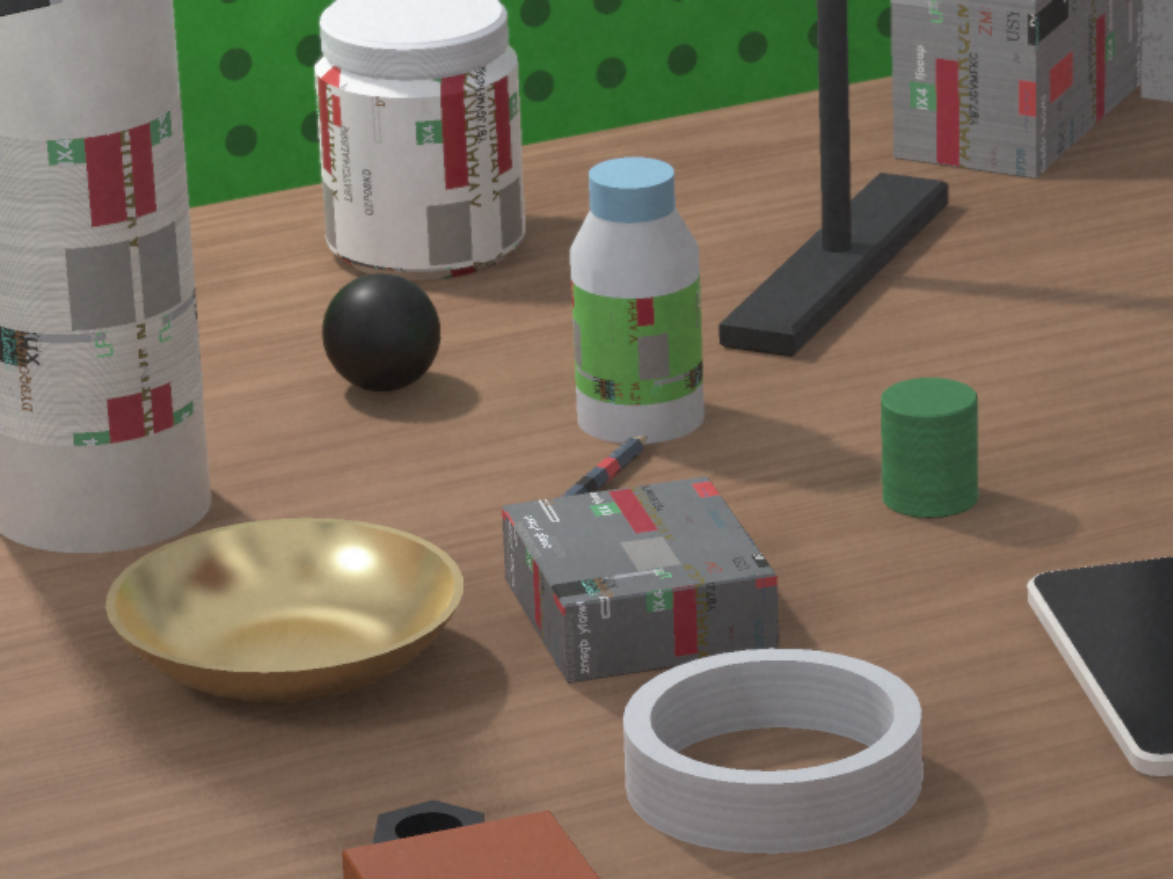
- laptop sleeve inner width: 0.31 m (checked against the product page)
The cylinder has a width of 0.03 m.
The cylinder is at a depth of 1.86 m.
